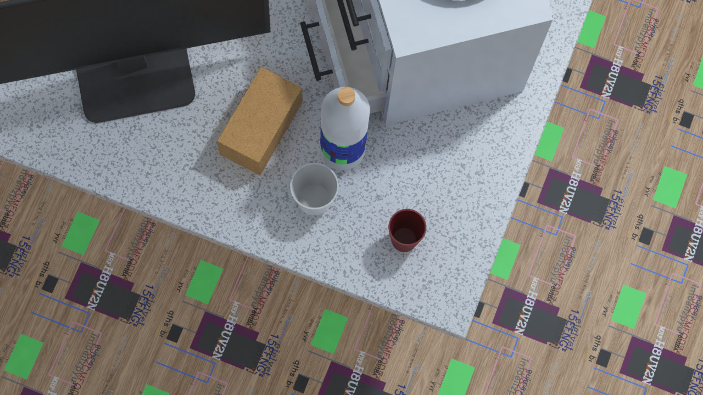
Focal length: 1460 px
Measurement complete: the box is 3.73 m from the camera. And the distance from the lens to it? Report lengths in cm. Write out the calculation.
Depth ≈ 373.0 cm, as given
There's nothing to calculate: the depth is 373.0 cm.
